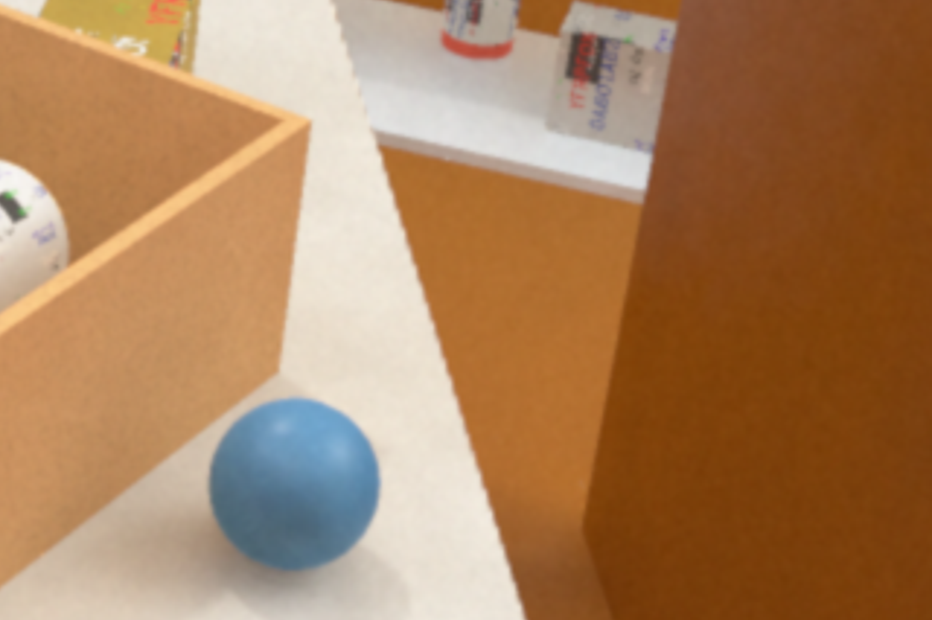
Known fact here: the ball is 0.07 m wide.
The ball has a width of 0.07 m.
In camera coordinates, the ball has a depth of 1.48 m.
